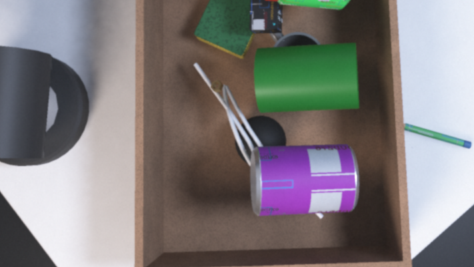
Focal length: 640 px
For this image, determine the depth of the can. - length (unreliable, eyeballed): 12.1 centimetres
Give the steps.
Real span ≈ 11.4 cm
Edge pixels: (251, 181), (359, 178)
Span in the image = √((359 - 251)² + (181 - 178)²) = 108 px
Distance = focal length × real span / span in the image = 640 × 11.4 / 108 = 67.6 cm
